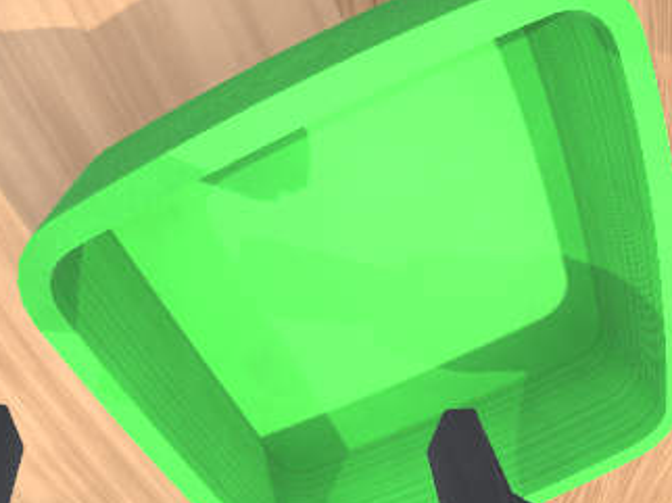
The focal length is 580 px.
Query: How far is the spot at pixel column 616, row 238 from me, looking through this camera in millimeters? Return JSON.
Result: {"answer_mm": 153}
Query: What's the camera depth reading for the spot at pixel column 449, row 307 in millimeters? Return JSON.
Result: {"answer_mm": 188}
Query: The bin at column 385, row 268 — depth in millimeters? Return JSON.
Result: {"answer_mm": 178}
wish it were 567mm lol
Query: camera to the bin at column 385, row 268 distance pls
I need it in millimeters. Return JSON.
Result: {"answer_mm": 178}
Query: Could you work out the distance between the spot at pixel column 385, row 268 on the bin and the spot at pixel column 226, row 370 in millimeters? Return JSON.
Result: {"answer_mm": 63}
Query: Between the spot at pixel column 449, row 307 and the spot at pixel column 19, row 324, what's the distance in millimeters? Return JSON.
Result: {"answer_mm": 144}
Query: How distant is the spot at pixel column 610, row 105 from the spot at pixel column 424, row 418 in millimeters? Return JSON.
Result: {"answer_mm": 132}
